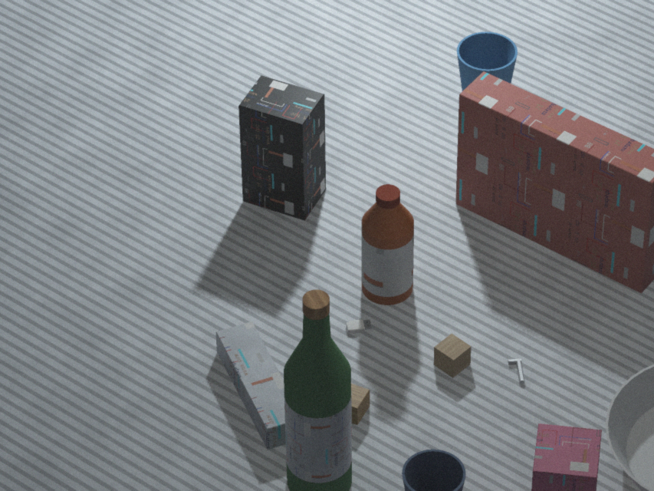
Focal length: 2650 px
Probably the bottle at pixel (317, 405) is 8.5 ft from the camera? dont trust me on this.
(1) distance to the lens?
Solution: 9.7 ft
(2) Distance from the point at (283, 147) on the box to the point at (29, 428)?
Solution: 1.6 ft
